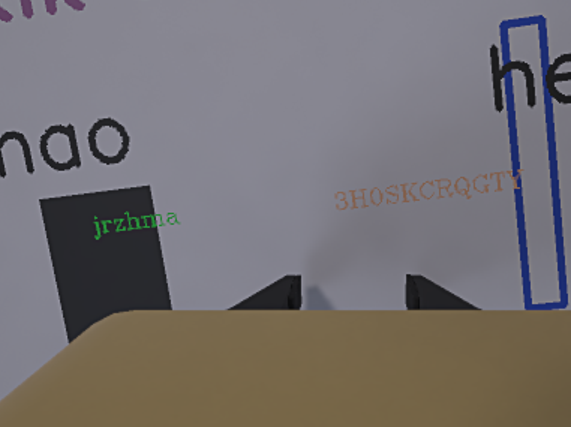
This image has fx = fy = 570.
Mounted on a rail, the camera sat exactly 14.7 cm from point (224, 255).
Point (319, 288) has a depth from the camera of 14.4 cm.
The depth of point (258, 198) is 14.3 cm.
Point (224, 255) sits 14.7 cm from the camera.
